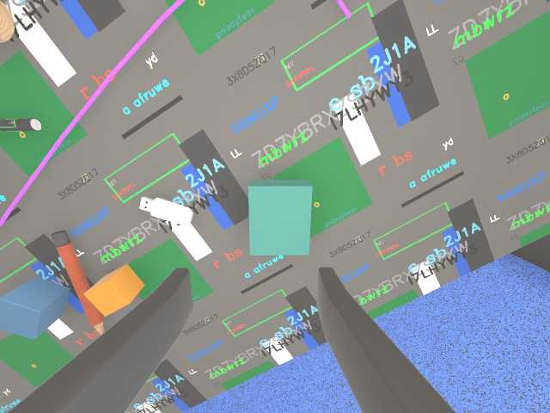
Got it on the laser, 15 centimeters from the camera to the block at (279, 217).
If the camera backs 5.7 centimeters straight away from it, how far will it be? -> That would be 20.7 centimeters.
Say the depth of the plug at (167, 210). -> The depth is 16.2 centimeters.
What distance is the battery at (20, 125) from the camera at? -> The depth is 14.3 centimeters.
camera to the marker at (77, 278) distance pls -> 17.4 centimeters.
